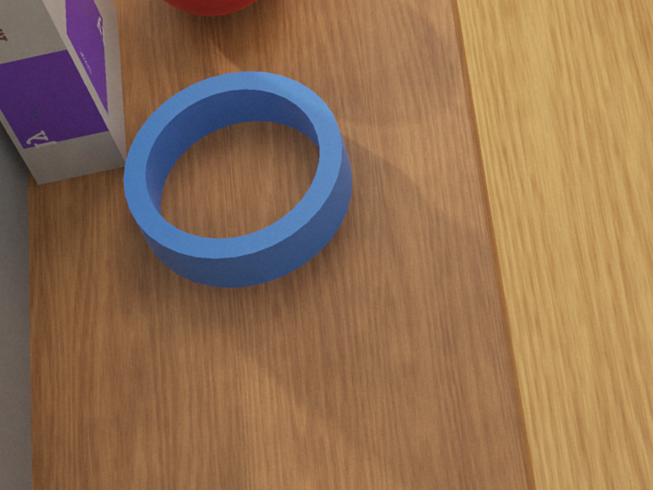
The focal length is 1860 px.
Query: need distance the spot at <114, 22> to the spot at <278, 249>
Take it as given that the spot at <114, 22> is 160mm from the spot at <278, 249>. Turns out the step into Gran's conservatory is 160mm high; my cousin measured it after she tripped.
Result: 160mm
